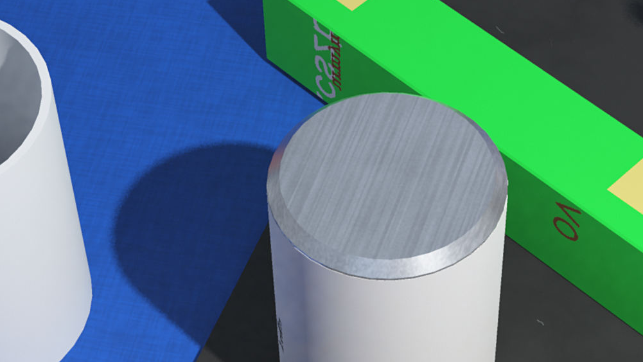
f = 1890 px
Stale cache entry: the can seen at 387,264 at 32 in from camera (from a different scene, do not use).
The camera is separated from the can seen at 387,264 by 21.9 in.
